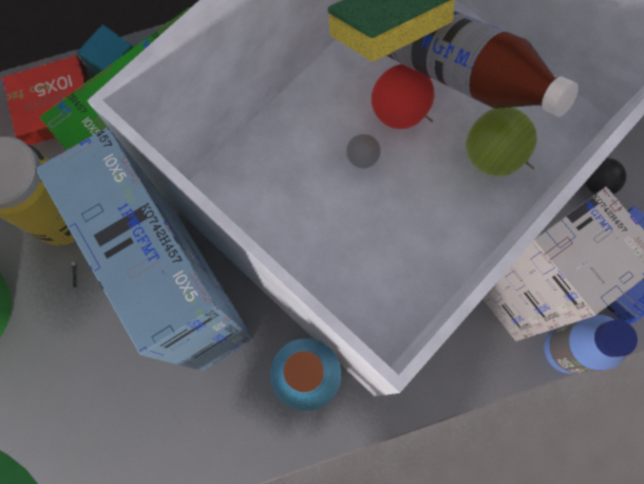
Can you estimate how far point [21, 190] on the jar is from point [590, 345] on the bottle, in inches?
19.5 in
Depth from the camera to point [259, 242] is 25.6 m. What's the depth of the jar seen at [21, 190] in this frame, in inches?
20.6 in
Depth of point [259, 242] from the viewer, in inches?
About 25.6 in, going by the photo. Is 25.6 m a typo?
